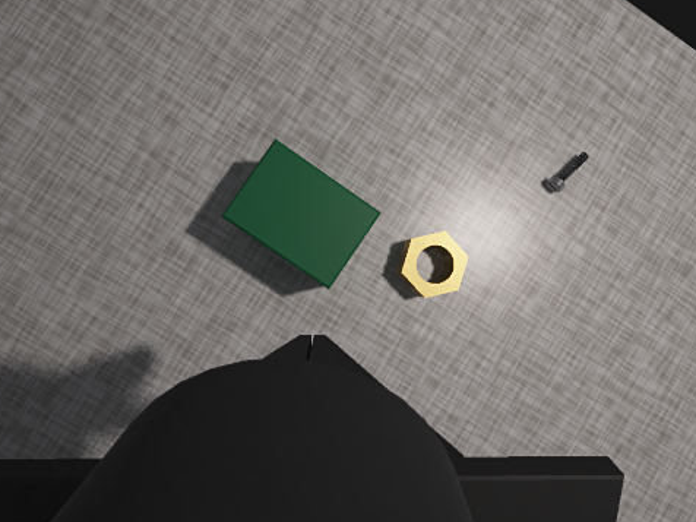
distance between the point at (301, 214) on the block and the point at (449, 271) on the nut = 0.108 meters
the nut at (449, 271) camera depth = 0.293 meters
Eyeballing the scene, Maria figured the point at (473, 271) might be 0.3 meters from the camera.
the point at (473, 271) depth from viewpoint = 0.308 meters
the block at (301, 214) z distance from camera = 0.246 meters
